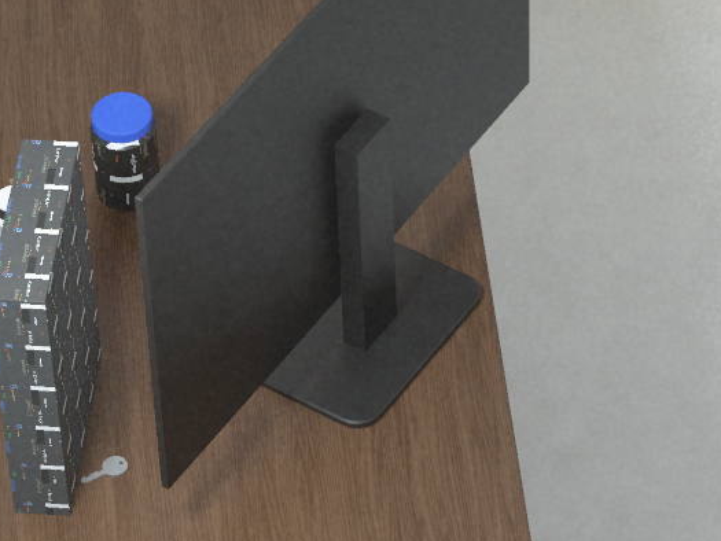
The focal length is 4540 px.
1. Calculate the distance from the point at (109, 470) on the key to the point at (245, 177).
0.38 metres
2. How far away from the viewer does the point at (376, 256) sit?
4.27 metres
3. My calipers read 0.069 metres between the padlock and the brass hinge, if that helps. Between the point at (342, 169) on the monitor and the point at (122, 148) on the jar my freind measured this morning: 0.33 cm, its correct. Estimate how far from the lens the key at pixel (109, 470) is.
4.26 metres
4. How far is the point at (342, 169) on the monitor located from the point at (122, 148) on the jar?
Roughly 0.33 metres. The 0.33 cm figure must have the wrong number or unit.
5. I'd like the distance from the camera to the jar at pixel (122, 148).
4.41 metres
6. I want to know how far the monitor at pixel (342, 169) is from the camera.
4.17 metres
